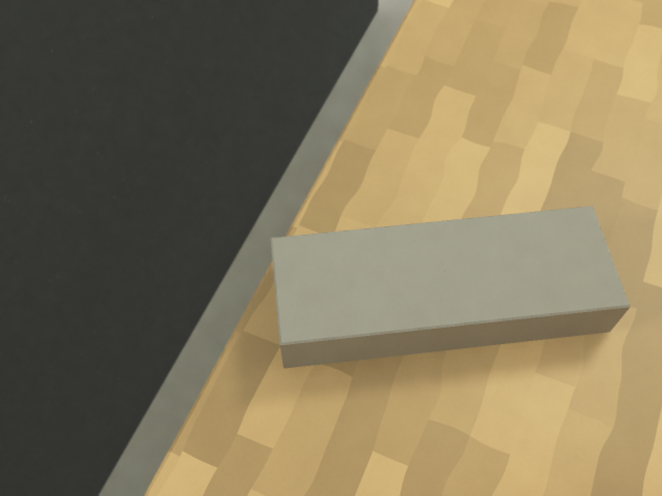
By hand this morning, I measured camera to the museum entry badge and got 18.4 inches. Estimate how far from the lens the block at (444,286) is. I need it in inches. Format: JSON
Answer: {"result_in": 13.6}
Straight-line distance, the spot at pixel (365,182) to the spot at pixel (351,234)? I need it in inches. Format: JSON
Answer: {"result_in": 2.5}
